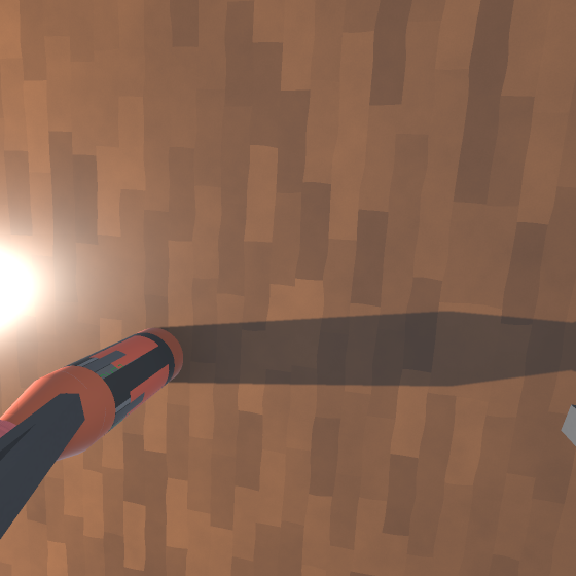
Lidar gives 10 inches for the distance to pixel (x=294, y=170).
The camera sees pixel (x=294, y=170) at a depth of 10 inches.
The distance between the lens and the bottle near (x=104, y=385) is 8 inches.
